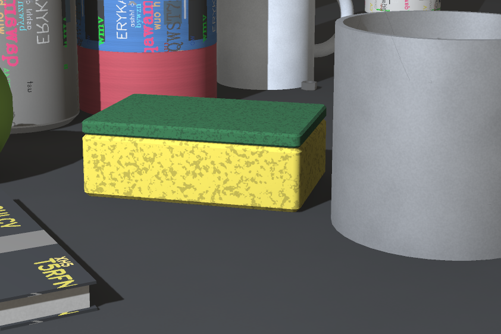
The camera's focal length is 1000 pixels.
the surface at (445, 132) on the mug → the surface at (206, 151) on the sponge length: 113 mm.
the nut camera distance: 683 mm.
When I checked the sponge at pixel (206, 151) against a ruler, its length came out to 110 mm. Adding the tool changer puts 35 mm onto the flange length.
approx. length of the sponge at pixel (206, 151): 110 mm.
